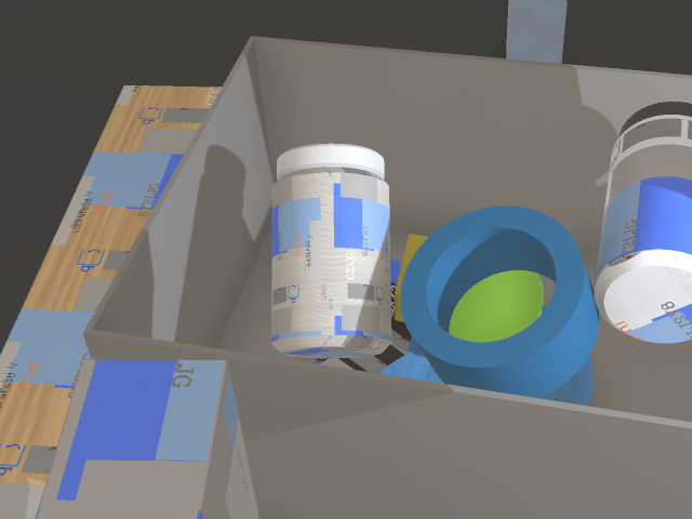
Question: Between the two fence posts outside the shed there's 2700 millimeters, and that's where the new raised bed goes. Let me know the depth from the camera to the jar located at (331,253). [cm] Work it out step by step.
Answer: Real size ≈ 7.3 cm
Edge pixels: (271, 250), (389, 250)
Apparent size = 389 − 271 = 118 px
Focal length ≈ 1100 px
Depth = focal length × real size ÷ apparent size = 1100 × 7.3 ÷ 118 = 68.1 cm
